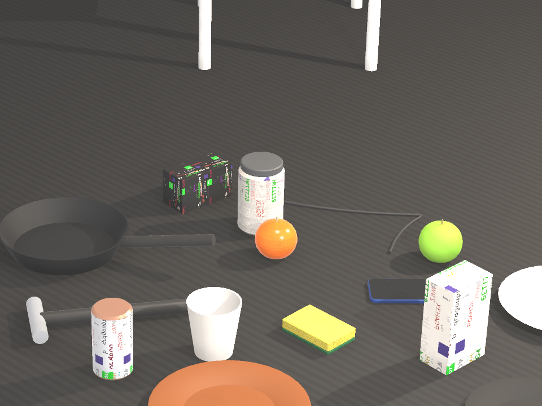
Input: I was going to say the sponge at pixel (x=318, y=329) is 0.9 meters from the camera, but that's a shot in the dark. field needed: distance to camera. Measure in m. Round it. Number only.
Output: 2.9
